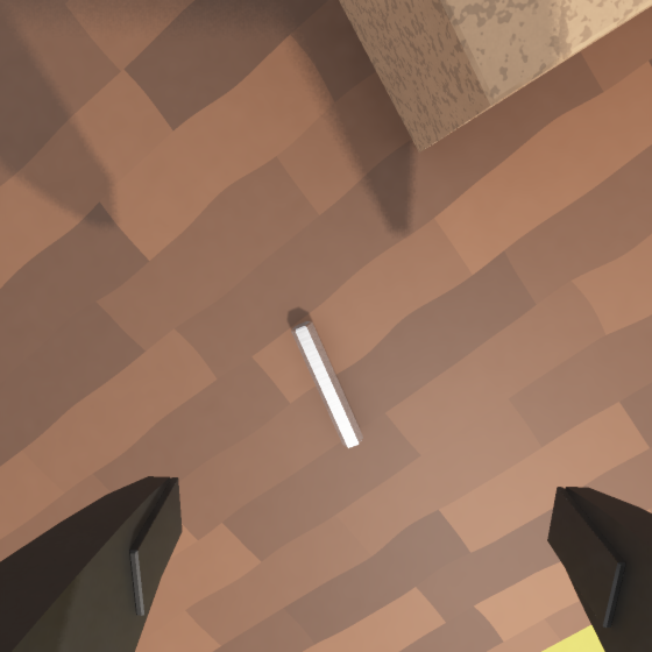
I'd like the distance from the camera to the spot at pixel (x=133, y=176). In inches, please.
about 6.6 inches
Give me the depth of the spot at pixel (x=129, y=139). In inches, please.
about 6.5 inches
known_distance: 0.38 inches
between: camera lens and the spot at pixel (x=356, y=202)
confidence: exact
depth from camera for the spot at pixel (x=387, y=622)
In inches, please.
about 8.6 inches
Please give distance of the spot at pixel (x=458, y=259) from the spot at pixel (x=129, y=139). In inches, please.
about 5.2 inches
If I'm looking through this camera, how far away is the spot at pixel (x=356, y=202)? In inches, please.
I think there's been a mix-up: it looks like 6.6 inches, not 0.38 inches.
